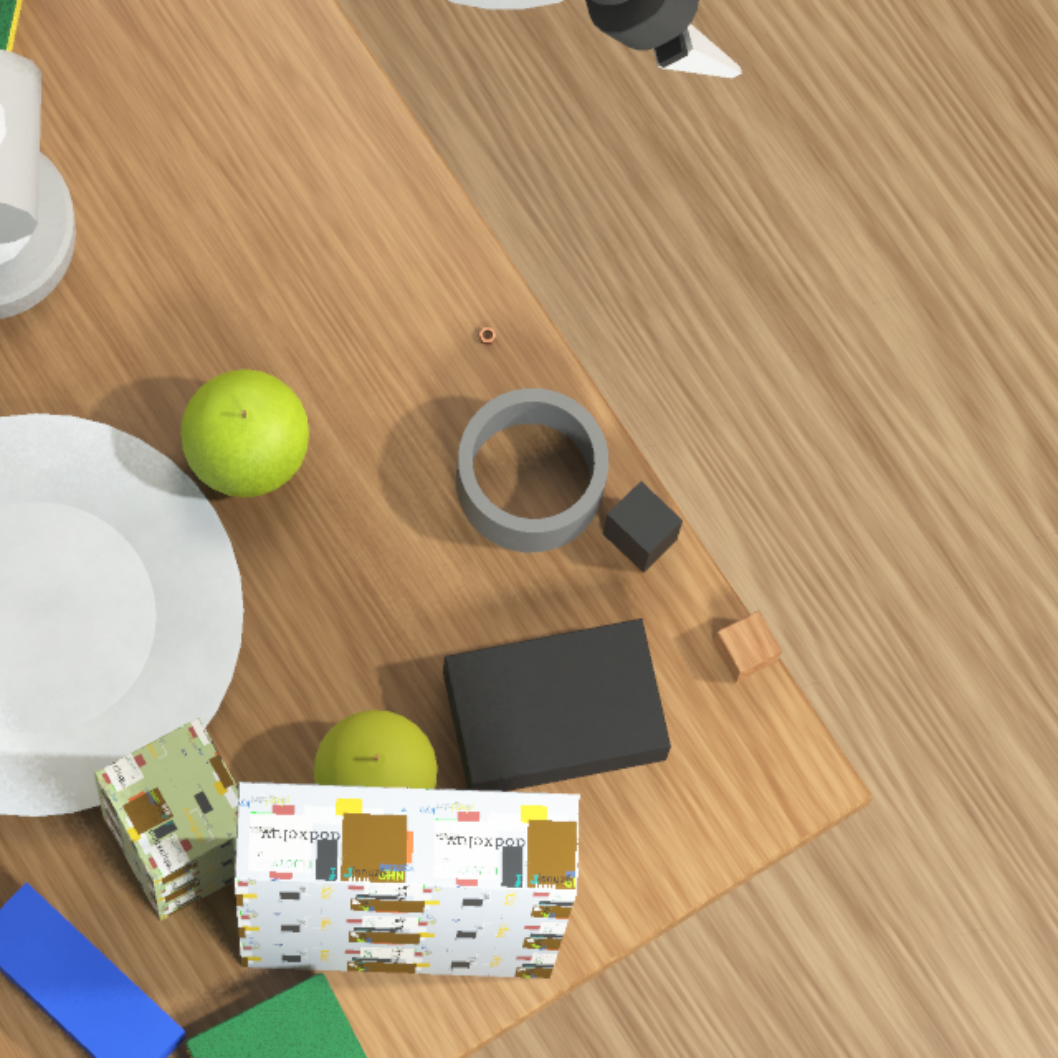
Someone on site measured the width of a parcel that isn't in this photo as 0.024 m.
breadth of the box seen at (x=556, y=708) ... 0.09 m
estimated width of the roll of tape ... 0.09 m
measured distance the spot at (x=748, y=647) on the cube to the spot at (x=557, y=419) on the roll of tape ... 0.19 m
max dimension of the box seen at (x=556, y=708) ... 0.13 m
